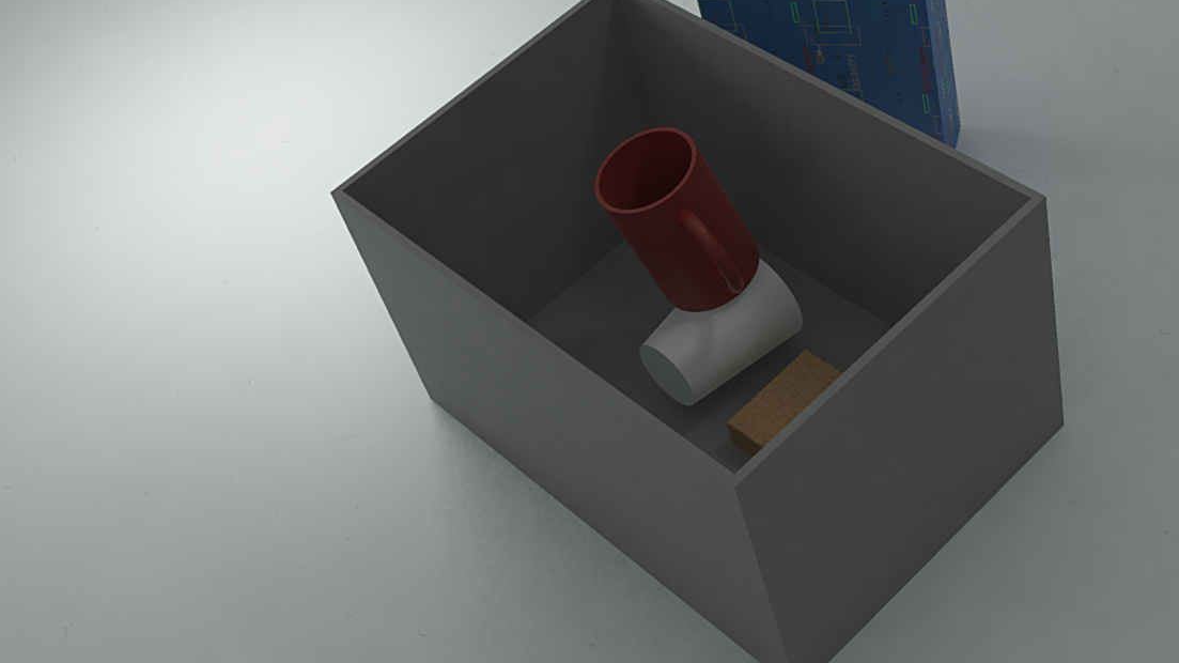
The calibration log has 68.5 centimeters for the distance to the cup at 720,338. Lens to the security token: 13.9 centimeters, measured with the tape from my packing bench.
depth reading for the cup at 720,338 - 68.5 centimeters
